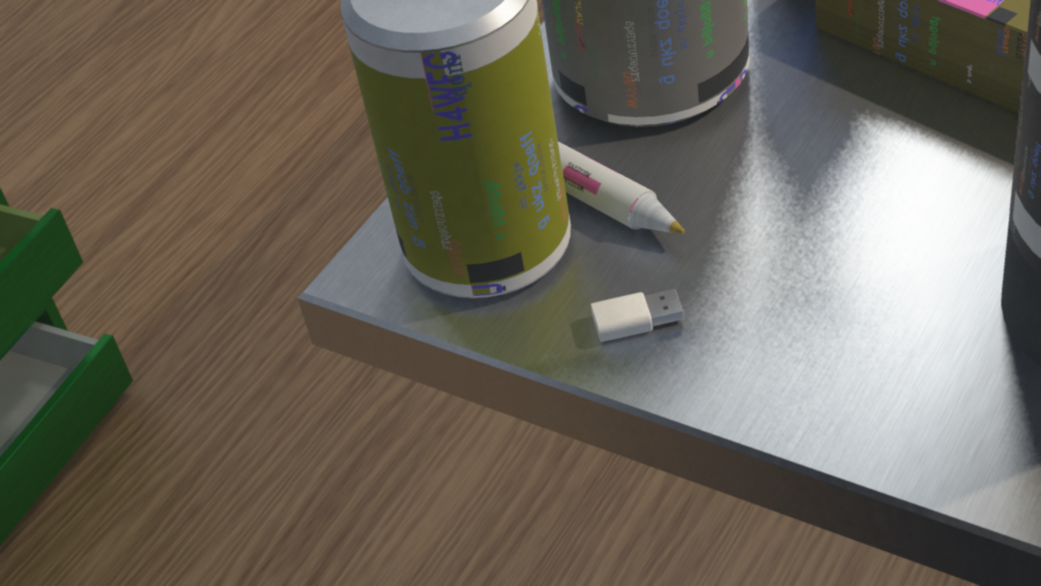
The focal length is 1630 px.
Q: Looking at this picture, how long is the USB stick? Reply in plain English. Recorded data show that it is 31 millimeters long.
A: No need to estimate: it's 31 millimeters.
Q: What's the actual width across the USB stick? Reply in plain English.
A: 15 millimeters wide.
